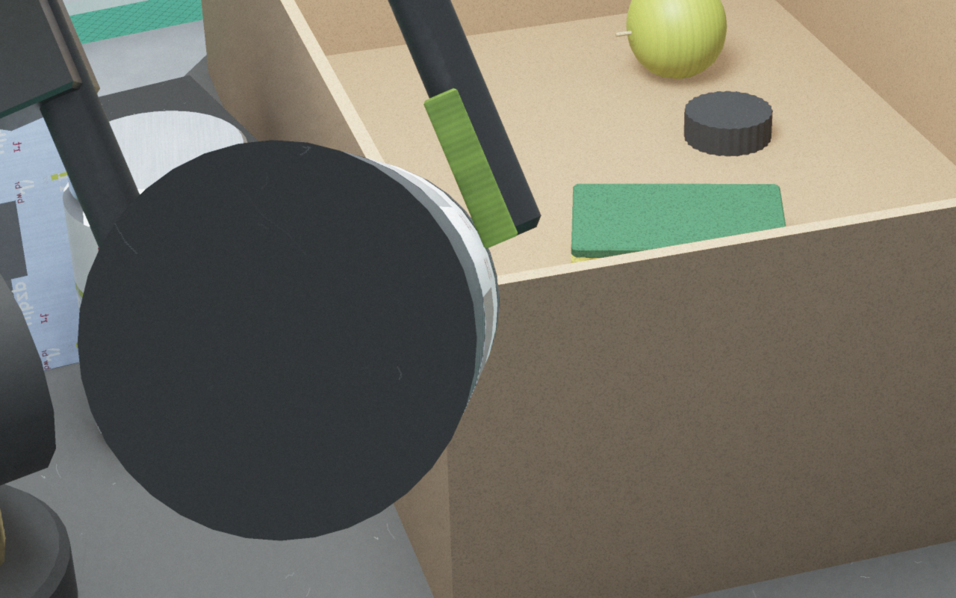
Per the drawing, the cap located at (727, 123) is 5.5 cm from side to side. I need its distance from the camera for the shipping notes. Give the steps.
Real size = 5.5 cm (from the question)
Edge pixels: (684, 122), (772, 125)
Size in the image = sqrt((772 - 684)**2 + (125 - 122)**2) = 88 px
Focal length ~ 2040 px
Distance from the camera = focal length * real size / size in the image = 2040 * 5.5 / 88 = 127.5 cm
